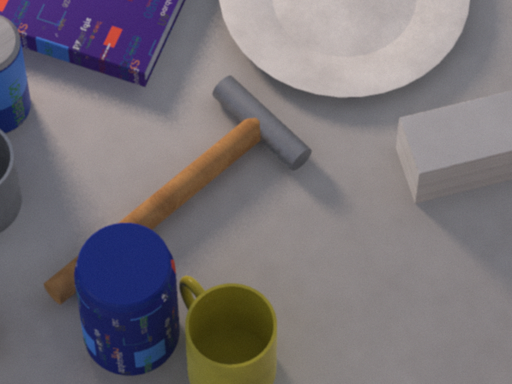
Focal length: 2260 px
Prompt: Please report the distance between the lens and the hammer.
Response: That's 2.12 m.

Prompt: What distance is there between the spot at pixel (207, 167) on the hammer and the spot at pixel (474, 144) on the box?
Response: Looks like 0.25 m.

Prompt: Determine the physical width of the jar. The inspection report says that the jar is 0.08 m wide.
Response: 0.08 m

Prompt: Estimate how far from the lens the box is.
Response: It's 1.98 m away.

